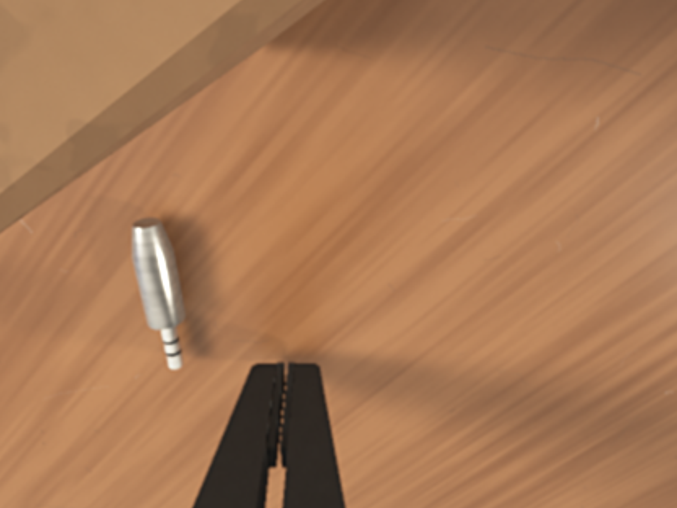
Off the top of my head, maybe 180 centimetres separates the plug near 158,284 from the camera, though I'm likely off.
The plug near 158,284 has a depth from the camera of 10 centimetres.
